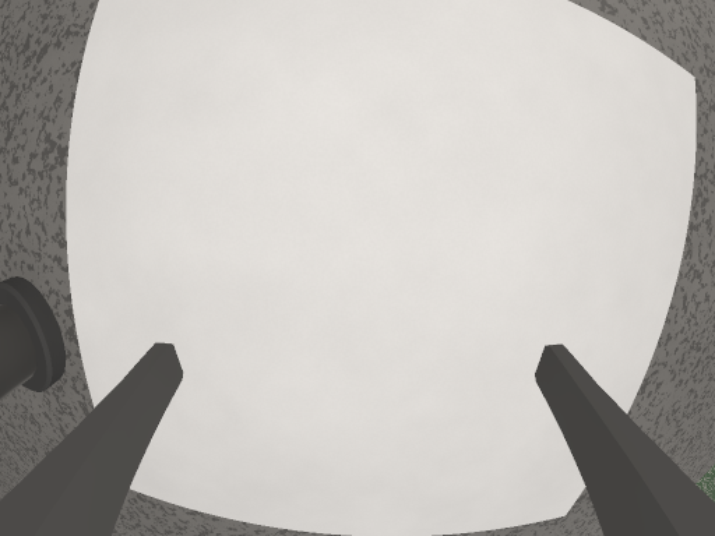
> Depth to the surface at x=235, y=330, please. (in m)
0.107m
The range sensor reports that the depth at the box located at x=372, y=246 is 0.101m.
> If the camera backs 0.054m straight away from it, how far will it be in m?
0.155m
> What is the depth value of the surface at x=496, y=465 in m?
0.124m
